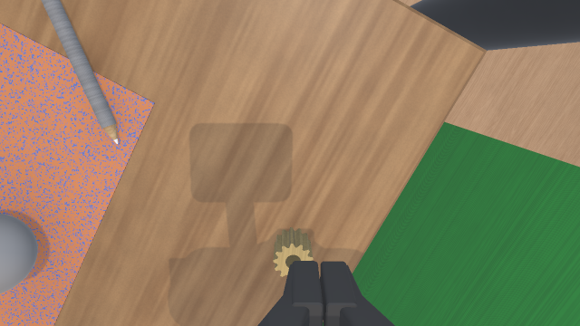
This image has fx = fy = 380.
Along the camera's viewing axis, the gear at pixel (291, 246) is 20.2 cm out.
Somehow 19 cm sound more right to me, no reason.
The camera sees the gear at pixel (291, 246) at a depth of 20.2 cm.
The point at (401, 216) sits 95.1 cm from the camera.
